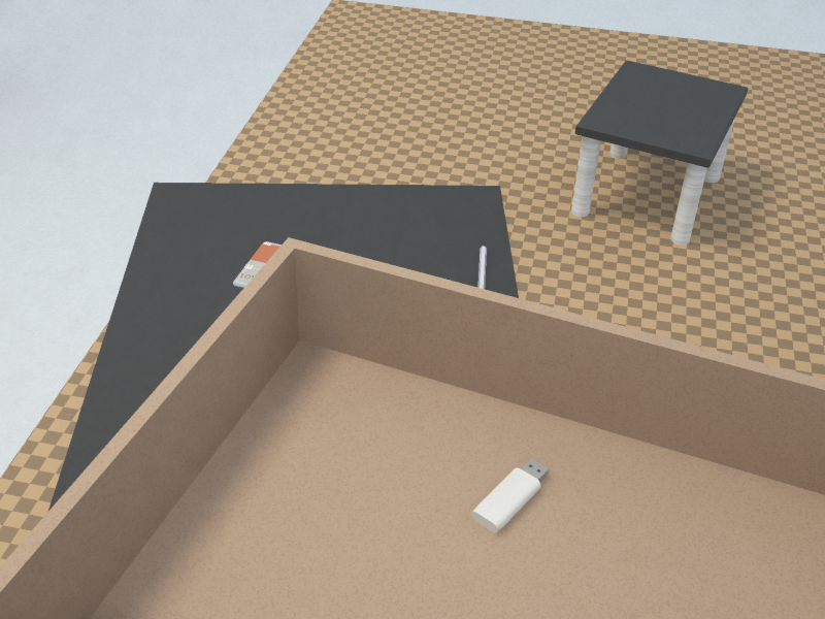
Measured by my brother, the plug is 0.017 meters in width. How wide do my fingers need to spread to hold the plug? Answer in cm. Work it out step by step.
Real span = 1.7 cm (your figure)
There's nothing to calculate: the width is 1.7 cm.
